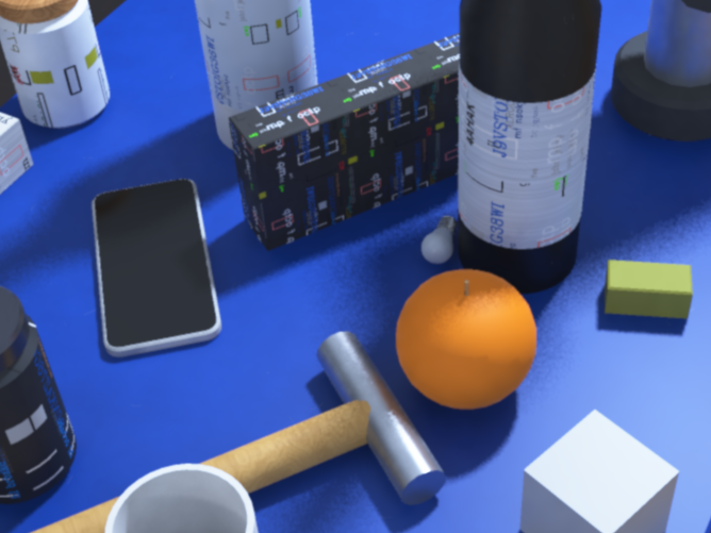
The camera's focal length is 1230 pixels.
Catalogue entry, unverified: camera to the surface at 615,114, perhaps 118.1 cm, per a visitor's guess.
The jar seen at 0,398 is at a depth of 61.2 cm.
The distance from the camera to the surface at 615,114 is 88.3 cm.
